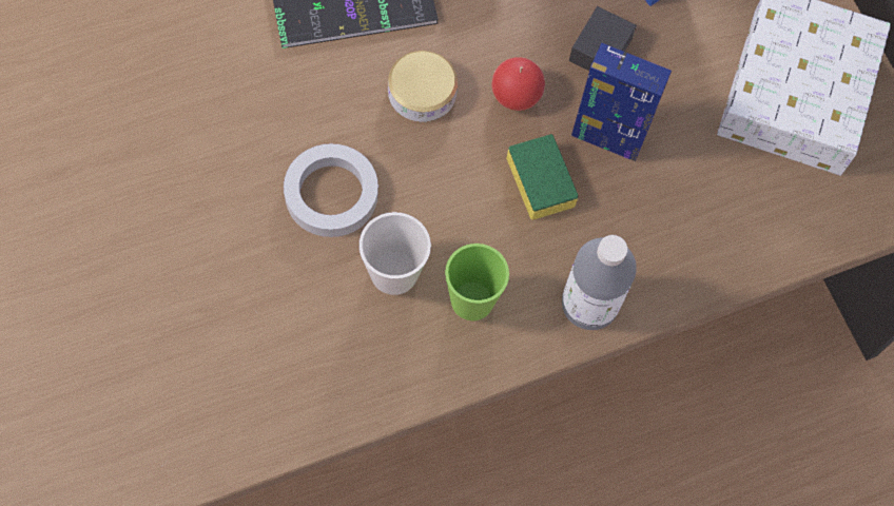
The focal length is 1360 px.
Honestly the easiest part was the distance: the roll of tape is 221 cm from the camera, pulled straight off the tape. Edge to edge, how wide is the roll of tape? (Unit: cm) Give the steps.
Depth = 221.0 cm (from the question)
Edges: (284, 190), (376, 190)
Size in pixels = 376 - 284 = 92 px
Actual size = depth · size in pixels / focal length = 221.0 · 92 / 1360 = 14.9 cm
